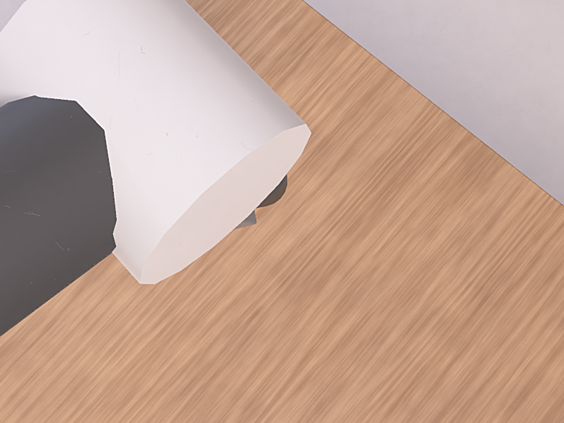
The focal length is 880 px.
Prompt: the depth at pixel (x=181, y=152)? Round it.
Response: 14 inches

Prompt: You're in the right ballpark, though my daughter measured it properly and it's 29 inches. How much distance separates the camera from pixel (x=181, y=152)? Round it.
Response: 29 inches

